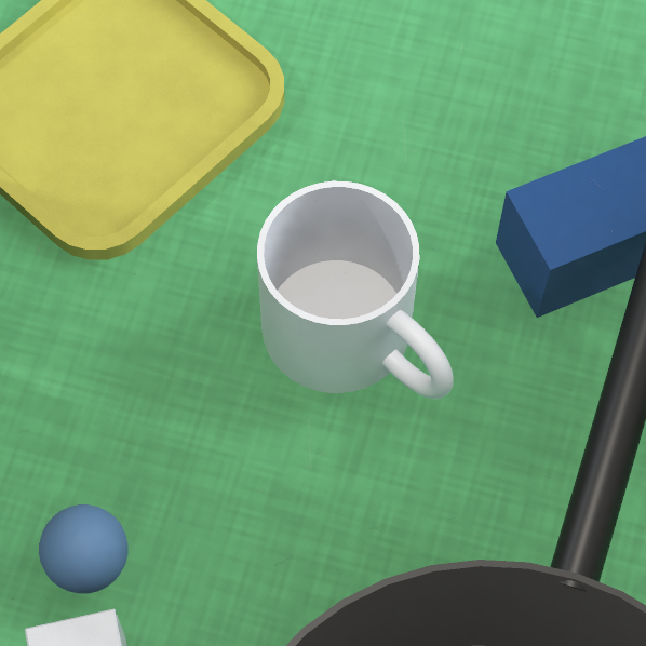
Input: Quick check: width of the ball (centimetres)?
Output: I'd put it at 3.9 cm.
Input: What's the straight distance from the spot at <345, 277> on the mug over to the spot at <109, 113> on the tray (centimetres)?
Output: Looks like 15.3 cm.
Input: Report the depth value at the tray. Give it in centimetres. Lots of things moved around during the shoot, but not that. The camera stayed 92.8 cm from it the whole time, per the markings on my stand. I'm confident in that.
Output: That's 92.8 cm.
